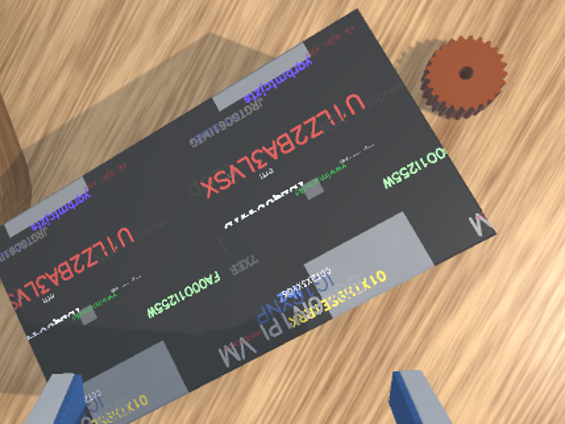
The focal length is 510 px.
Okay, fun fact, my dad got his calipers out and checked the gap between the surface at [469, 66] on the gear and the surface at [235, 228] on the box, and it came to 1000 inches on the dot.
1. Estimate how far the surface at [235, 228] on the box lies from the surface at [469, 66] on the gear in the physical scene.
I think there's been a mix-up: it looks like 5.9 inches, not 1000 inches.
